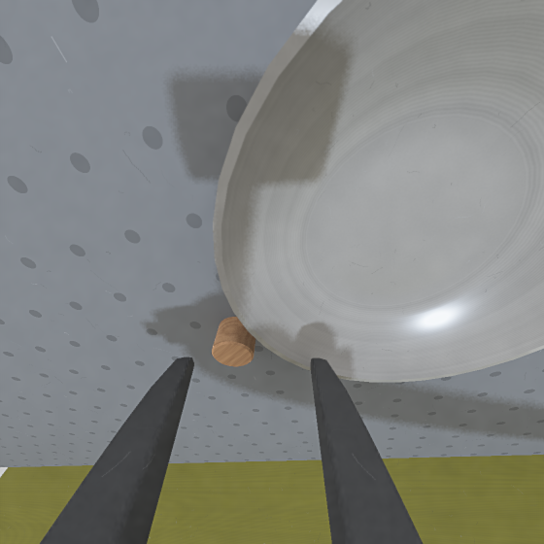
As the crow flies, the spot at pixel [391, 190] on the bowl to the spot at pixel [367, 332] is 8.4 cm.
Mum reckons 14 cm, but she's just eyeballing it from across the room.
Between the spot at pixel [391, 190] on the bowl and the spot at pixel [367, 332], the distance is 8.4 cm.
